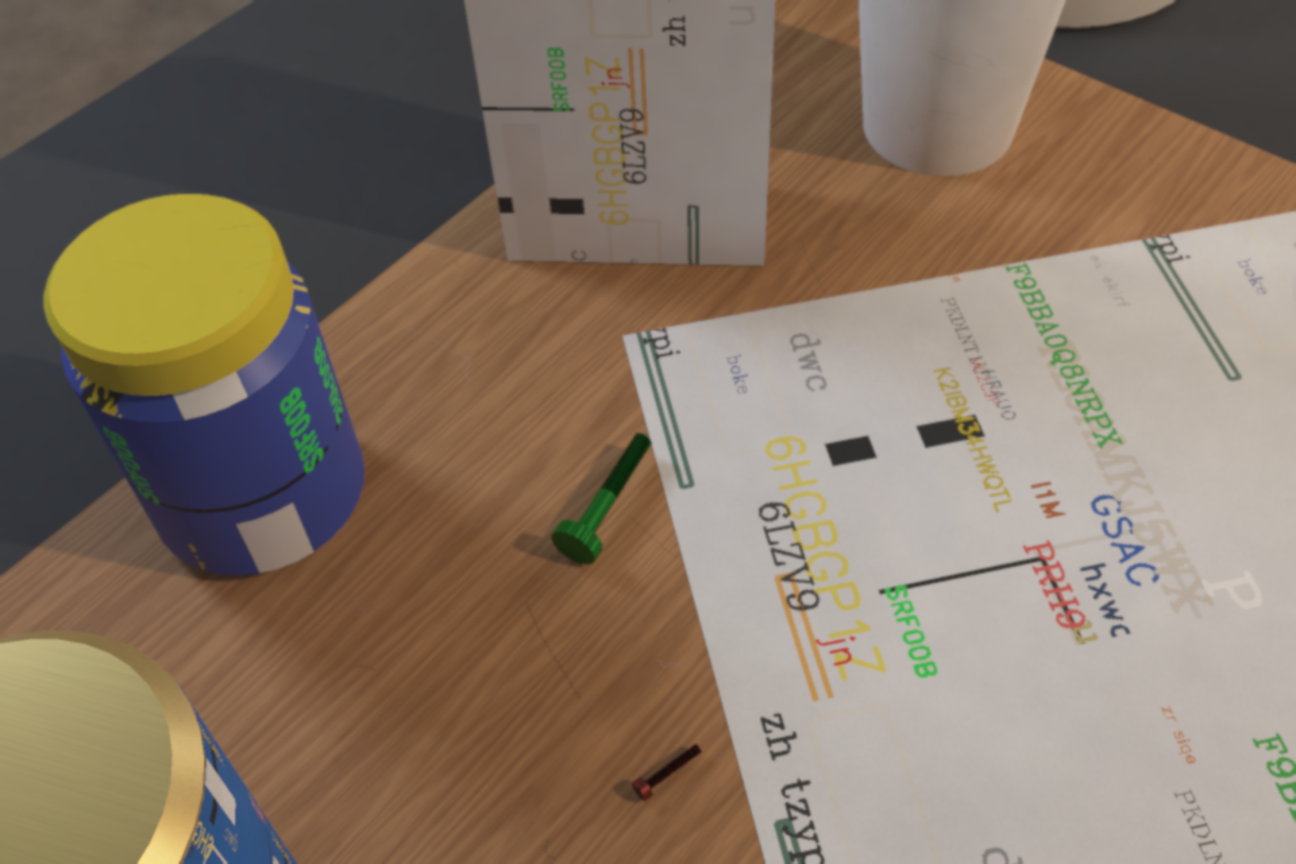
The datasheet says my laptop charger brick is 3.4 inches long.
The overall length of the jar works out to 4.1 inches.
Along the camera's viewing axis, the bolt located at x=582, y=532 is 15 inches out.
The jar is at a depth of 12.9 inches.
